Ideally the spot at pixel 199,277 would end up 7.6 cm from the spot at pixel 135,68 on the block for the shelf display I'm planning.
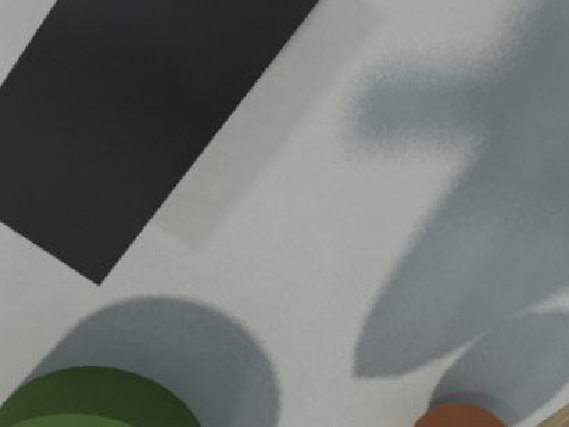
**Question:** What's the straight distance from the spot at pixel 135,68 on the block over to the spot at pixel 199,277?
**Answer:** About 6.7 cm

